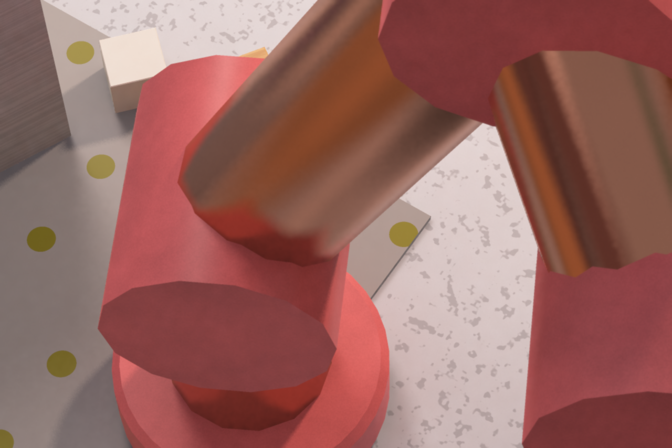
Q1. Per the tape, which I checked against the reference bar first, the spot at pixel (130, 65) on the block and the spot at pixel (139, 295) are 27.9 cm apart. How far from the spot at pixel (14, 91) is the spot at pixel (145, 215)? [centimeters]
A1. 21.9 cm.

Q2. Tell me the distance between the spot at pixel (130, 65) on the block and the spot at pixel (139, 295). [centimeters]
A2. 27.9 cm.

